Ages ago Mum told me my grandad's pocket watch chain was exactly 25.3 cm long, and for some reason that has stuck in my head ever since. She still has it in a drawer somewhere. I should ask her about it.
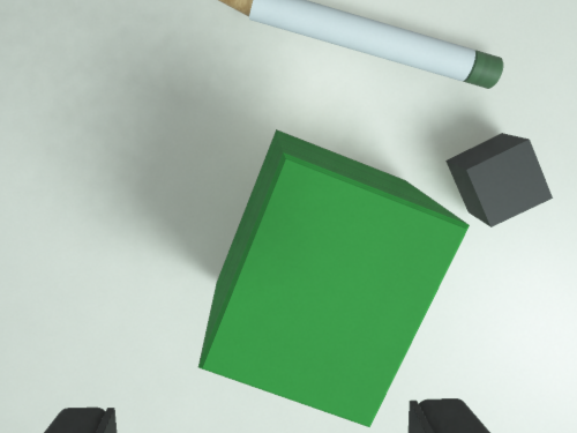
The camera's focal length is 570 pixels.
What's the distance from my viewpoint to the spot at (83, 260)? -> Around 23.8 cm
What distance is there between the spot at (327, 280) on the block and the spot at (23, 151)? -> Around 14 cm
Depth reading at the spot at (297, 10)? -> Around 20.8 cm
